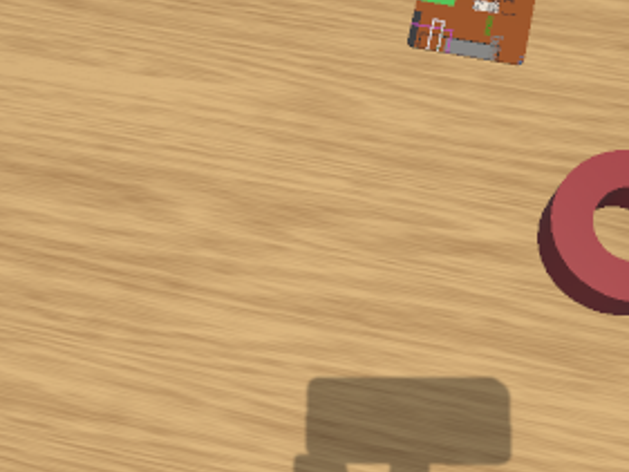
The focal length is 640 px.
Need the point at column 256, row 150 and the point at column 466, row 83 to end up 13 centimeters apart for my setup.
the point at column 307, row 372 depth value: 26 centimeters
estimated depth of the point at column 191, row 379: 26 centimeters
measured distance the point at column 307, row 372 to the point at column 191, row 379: 5 centimeters
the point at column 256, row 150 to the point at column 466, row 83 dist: 10 centimeters
